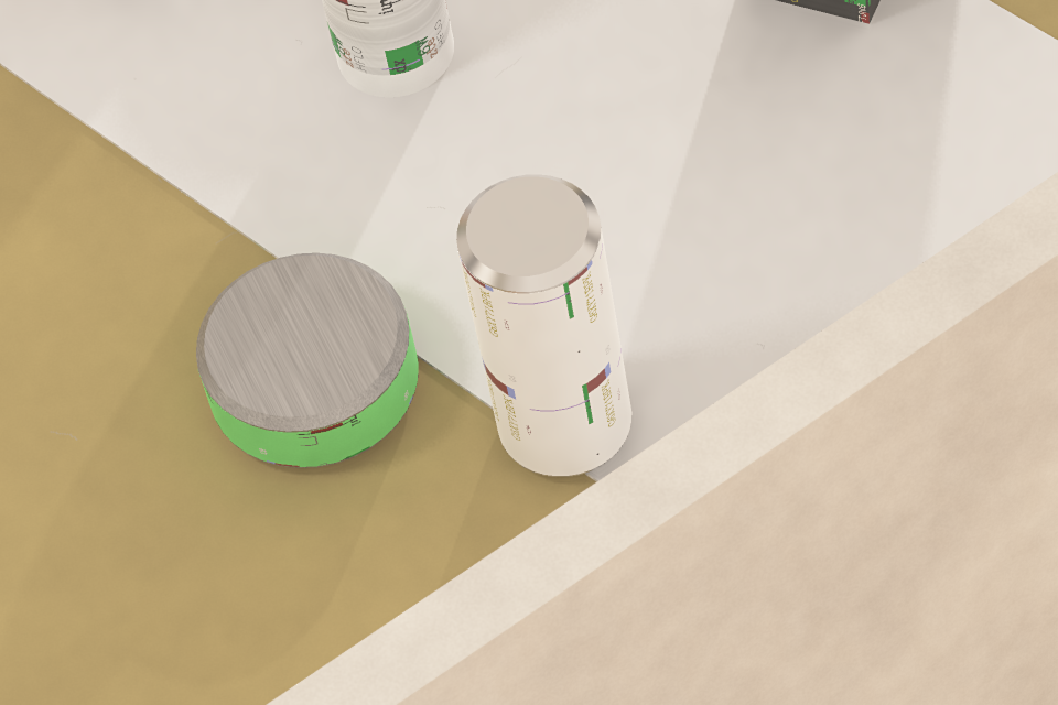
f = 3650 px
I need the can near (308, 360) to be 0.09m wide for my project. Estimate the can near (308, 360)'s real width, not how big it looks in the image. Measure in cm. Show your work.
Distance ≈ 143.2 cm
Opposite edges: (206, 394), (409, 326)
Apparent size = sqrt((409 - 206)^2 + (394 - 326)^2) = 214 px
True size = distance * apparent size / focal length = 143.2 * 214 / 3650 = 8.4 cm
